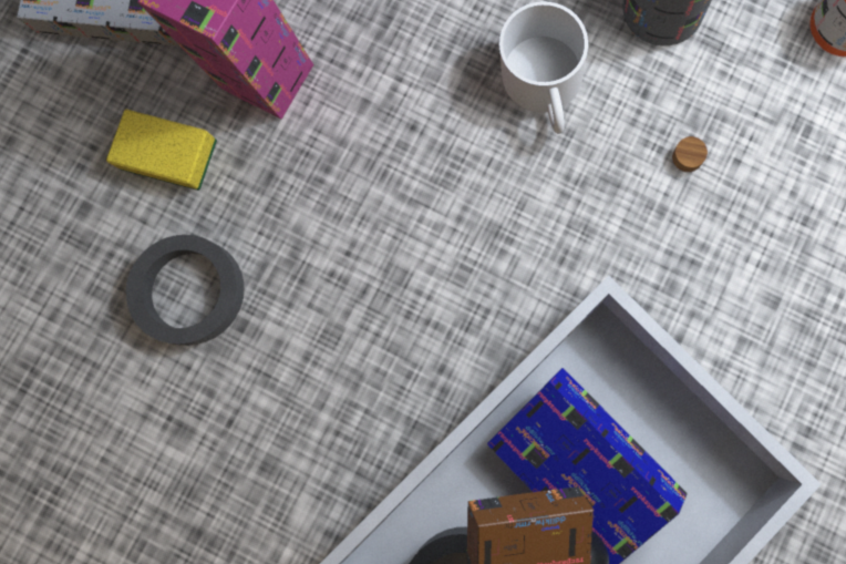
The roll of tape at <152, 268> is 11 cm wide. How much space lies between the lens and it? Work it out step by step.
True size = 11.0 cm (from the question)
Edges: (133, 265), (235, 316)
Apparent size = sqrt((235 - 133)^2 + (316 - 265)^2) = 114 px
Focal length: about 880 px
Distance from the camera = focal length * true size / apparent size = 880 * 11.0 / 114 = 84.9 cm
